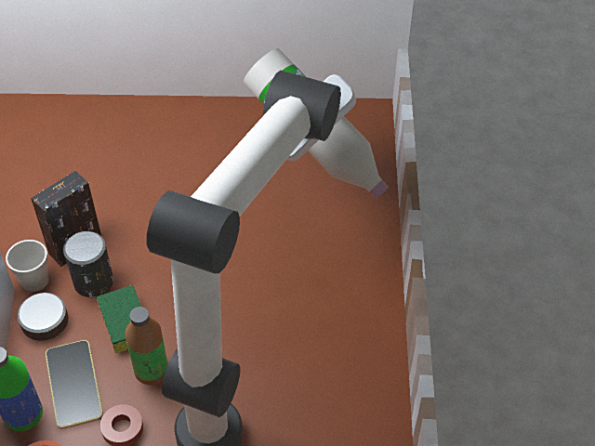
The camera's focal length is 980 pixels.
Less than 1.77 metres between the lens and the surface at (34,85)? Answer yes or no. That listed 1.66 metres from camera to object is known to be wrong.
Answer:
No.
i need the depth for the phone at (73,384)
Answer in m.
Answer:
1.67 metres.
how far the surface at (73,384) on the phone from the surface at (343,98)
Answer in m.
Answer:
0.66 metres.
